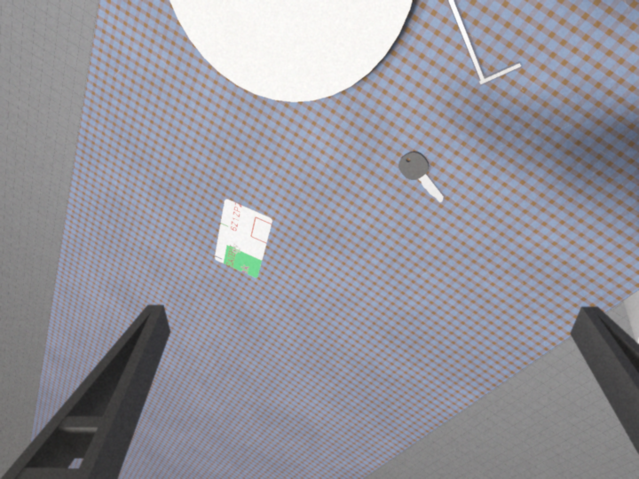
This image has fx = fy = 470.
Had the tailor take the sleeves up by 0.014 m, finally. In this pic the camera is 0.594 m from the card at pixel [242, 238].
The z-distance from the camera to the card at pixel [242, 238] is 0.594 m.
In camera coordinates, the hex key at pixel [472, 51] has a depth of 0.394 m.
